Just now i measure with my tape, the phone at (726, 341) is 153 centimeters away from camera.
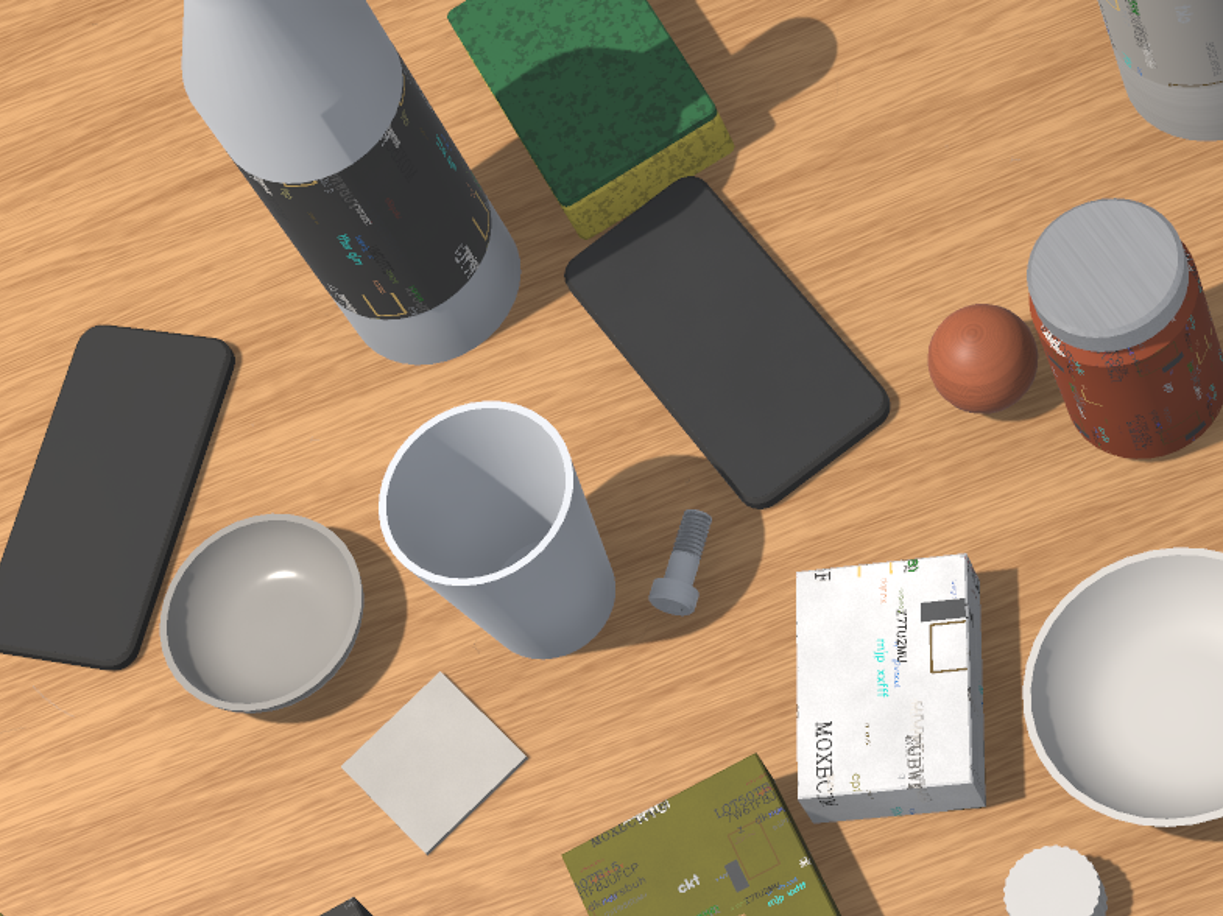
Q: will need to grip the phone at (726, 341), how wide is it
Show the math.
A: Distance from the camera = 153.0 cm (your figure)
Opposite edges: (657, 398), (795, 285)
Apparent size = √((795 − 657)² + (398 − 285)²) = 178 px
Focal length ≈ 3810 px
Real size = distance from the camera × apparent size / focal length = 153.0 × 178 / 3810 = 7.1 cm
